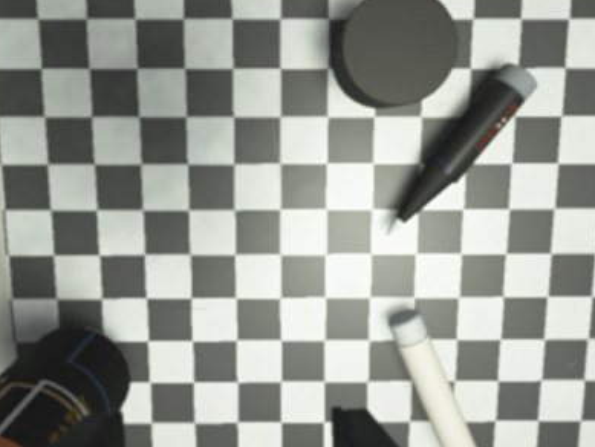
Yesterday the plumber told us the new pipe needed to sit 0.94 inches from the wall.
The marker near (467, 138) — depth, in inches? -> 9.1
